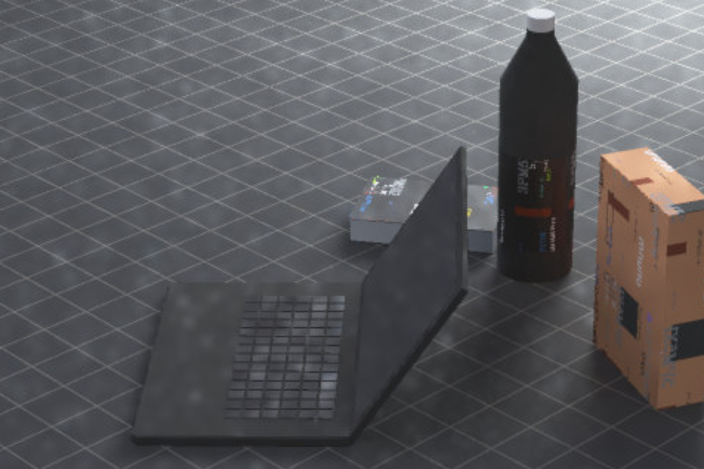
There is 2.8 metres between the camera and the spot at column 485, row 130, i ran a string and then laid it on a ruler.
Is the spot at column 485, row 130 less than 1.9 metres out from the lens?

no

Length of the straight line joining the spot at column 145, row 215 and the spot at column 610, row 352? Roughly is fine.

0.7 metres

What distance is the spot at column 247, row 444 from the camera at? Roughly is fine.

2.1 metres

